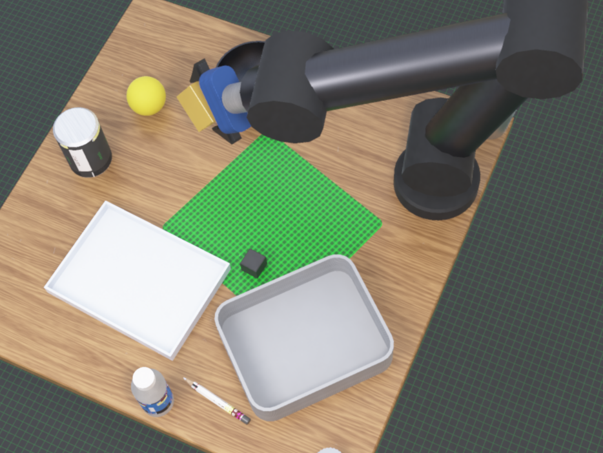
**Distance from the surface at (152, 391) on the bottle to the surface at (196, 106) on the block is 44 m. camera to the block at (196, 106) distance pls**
156 cm

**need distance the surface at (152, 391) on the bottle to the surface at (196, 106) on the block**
Roughly 44 cm. The 44 m figure must have the wrong number or unit.

